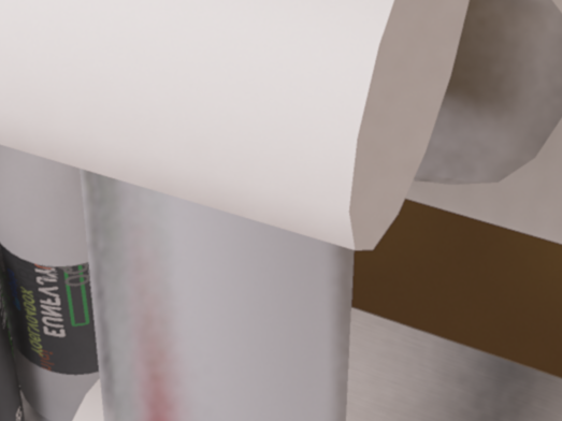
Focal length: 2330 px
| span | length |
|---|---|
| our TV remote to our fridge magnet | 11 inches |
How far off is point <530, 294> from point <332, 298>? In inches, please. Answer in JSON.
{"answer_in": 34.9}
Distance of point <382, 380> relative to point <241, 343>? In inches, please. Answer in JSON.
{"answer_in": 14.6}
